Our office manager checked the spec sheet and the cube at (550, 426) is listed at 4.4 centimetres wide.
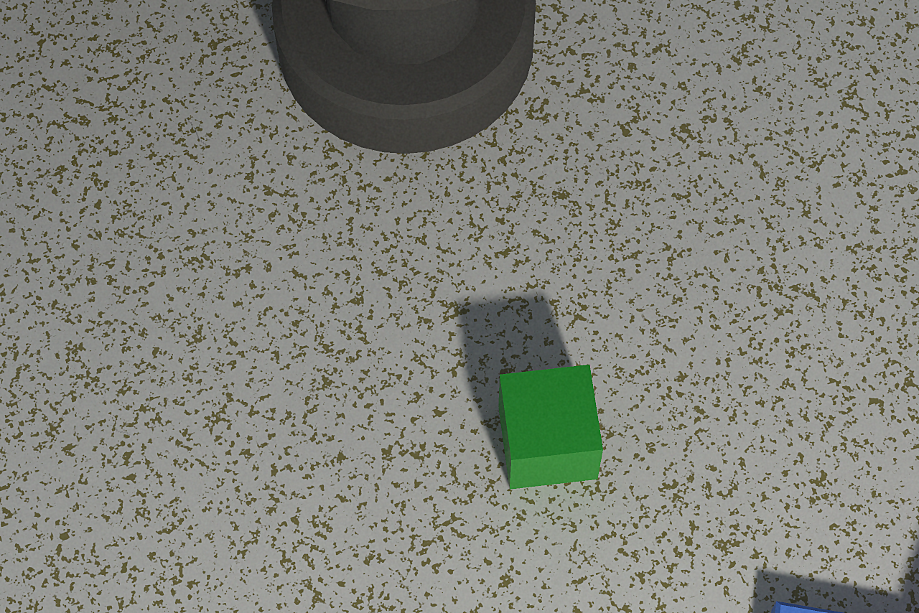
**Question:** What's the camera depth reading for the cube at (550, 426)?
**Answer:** 88.4 centimetres

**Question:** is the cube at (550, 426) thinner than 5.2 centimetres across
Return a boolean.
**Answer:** true

